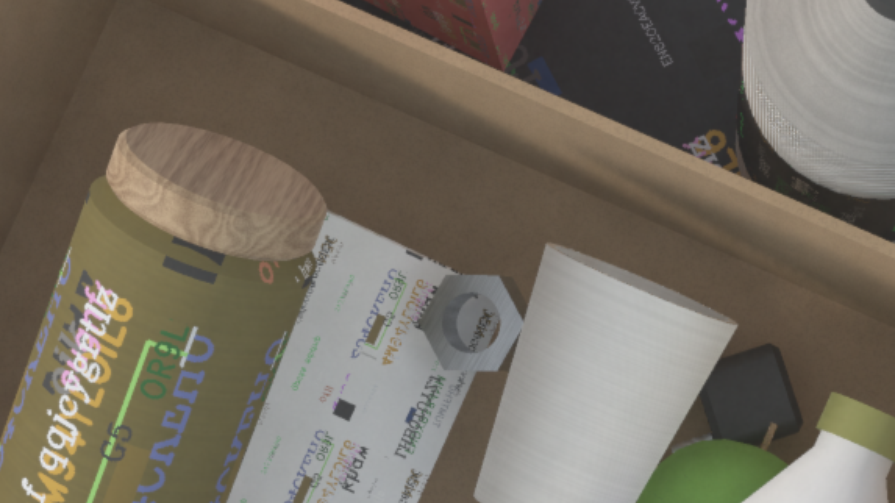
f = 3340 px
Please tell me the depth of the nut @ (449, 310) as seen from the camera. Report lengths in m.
1.125m.
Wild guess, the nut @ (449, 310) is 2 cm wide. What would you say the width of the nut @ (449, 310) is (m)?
0.035m.
